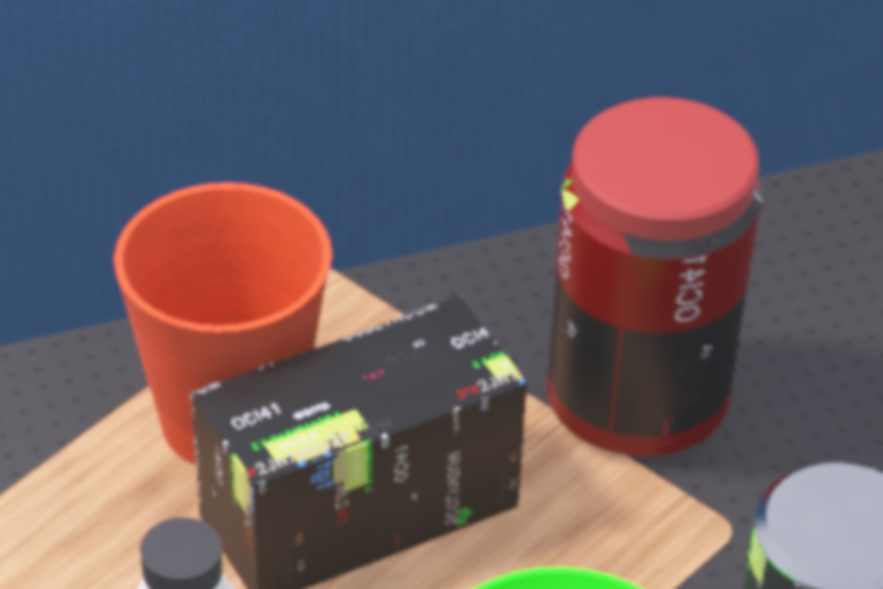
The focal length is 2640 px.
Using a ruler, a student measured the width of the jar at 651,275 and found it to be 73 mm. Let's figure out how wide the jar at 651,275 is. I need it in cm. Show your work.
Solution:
Physical span ~ 7.3 cm (from the question)
No estimate is needed, so the answer is 7.3 cm.
